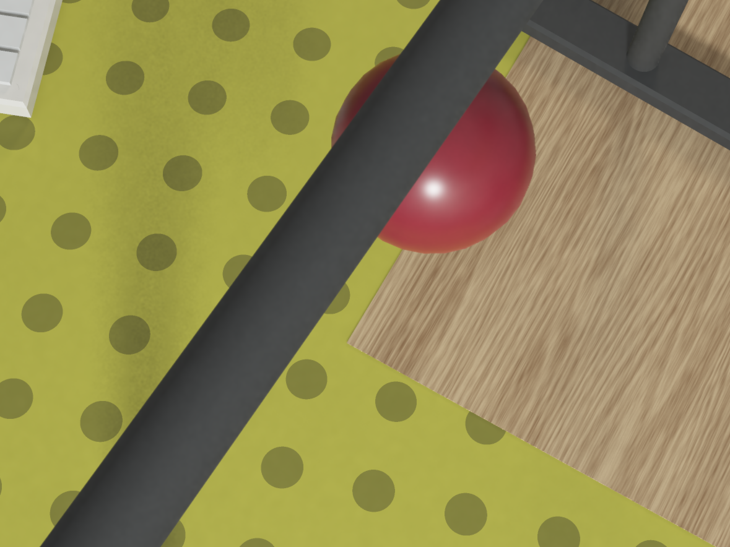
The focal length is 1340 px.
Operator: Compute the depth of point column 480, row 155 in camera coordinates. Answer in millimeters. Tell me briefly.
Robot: Close to 262 mm.
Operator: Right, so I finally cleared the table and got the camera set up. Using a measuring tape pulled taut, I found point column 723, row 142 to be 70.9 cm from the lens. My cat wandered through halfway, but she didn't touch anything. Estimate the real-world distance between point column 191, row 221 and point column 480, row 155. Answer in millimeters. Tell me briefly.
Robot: I get 422 mm.
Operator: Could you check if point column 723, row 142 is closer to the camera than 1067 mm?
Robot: Yes
